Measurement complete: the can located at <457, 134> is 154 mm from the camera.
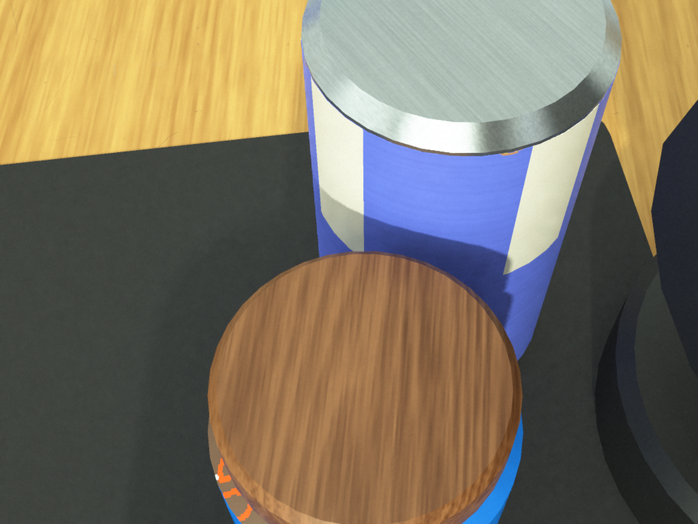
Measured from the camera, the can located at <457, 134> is 154 mm away.
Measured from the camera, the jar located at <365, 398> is 154 mm away.
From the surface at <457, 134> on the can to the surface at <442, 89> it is 9 mm.
